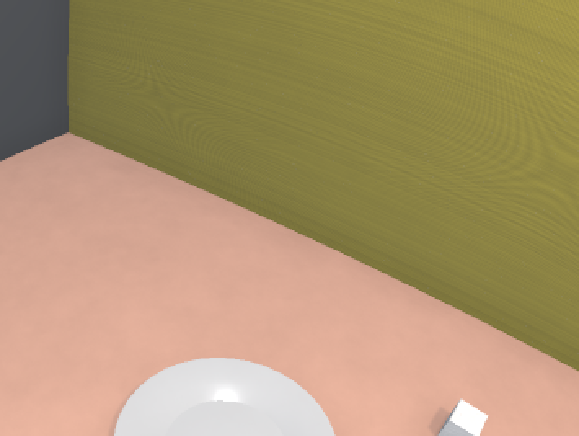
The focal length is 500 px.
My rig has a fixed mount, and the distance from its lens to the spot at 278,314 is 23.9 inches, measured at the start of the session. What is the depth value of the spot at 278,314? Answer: 23.9 inches
